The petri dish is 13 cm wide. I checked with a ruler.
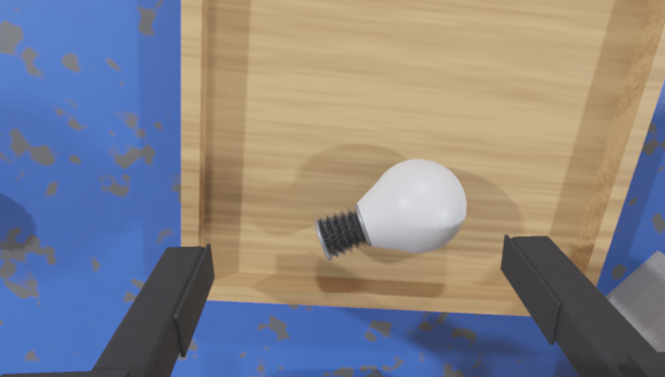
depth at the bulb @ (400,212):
13.5 cm
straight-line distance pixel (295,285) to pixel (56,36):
10.3 cm
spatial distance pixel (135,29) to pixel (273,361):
12.4 cm
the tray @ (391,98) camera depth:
14.9 cm
